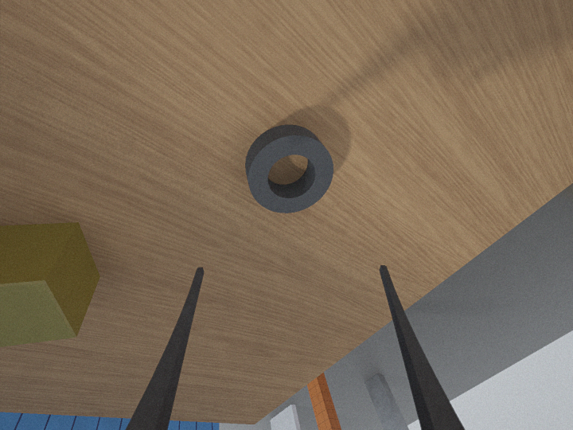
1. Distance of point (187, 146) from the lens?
approx. 180 mm
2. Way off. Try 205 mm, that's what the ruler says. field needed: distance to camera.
205 mm
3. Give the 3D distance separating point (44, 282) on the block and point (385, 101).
approx. 258 mm
